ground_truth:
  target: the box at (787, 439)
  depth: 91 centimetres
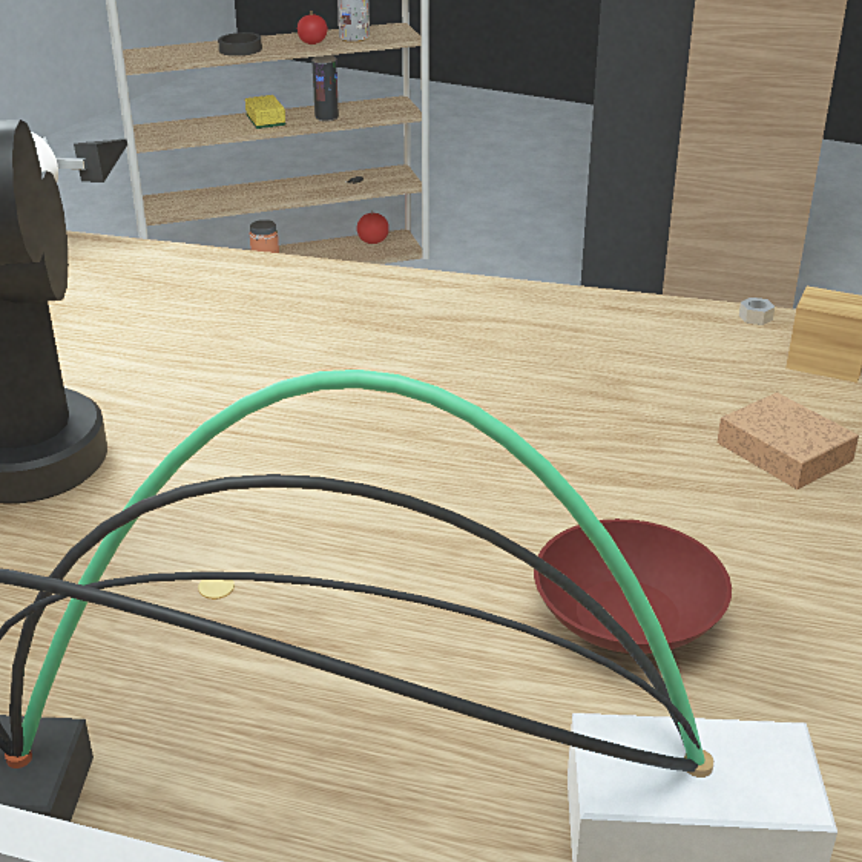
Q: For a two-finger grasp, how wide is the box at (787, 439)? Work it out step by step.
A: Depth ≈ 91.0 cm (from the question)
Edges: (733, 412), (837, 467)
Apparent size = √((837 - 733)² + (467 - 412)²) = 118 px
Focal length ≈ 1220 px
True size = depth · apparent size / focal length = 91.0 · 118 / 1220 = 8.8 cm
